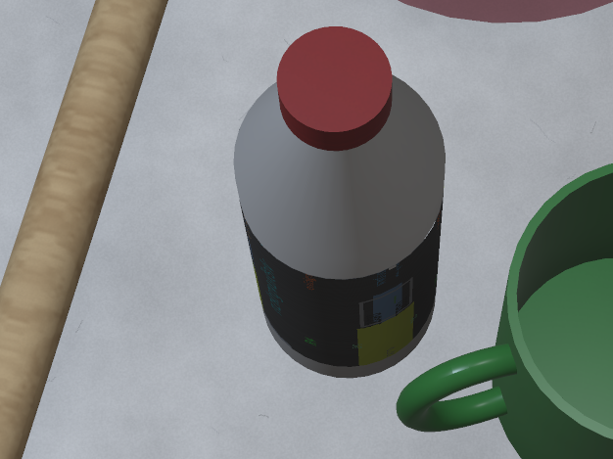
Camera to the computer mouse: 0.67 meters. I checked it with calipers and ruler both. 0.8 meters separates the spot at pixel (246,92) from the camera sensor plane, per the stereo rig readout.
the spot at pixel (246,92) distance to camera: 0.8 meters
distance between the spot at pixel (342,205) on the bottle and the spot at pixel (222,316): 0.18 meters
